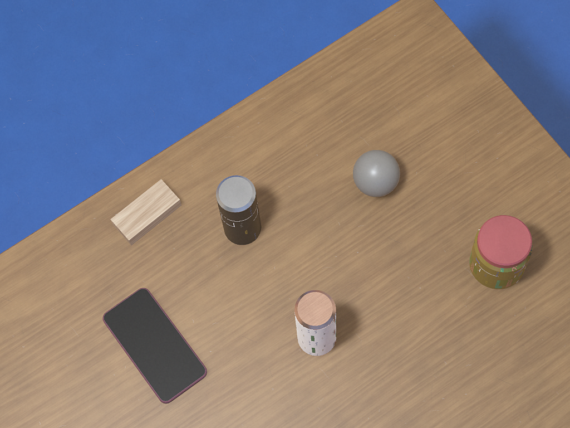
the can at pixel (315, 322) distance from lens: 5.3 feet
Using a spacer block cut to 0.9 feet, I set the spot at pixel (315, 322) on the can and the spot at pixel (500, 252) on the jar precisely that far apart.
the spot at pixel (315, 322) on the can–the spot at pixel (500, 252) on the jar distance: 0.9 feet
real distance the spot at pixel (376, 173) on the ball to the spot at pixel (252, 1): 3.3 feet
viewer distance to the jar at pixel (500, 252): 5.7 feet
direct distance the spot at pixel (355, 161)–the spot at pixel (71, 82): 3.3 feet
